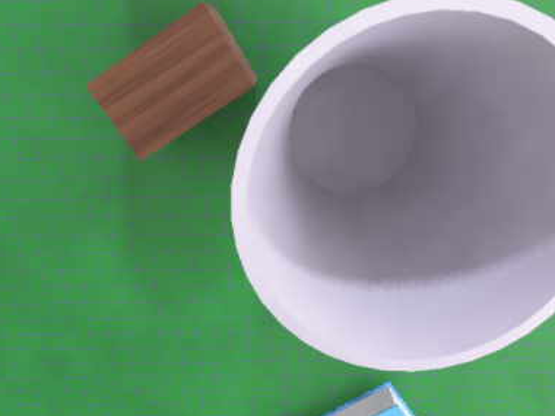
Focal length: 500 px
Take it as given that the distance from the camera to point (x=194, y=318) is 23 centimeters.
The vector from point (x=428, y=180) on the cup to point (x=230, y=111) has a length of 8.1 centimeters.
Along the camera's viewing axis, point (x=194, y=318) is 23 centimeters out.
